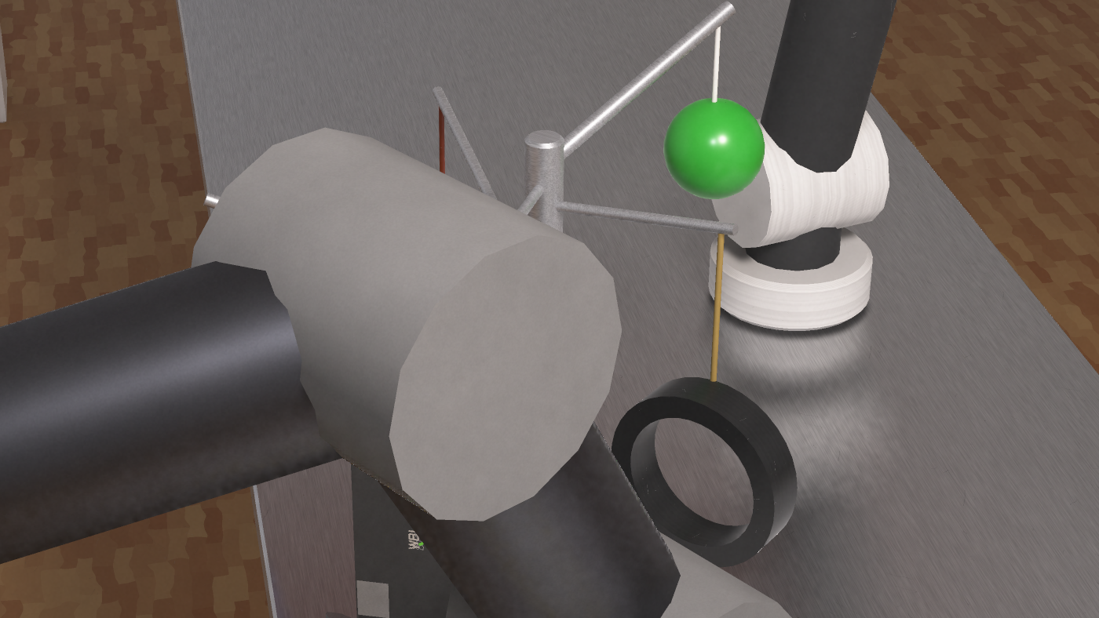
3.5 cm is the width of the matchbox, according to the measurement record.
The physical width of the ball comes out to 5.6 cm.
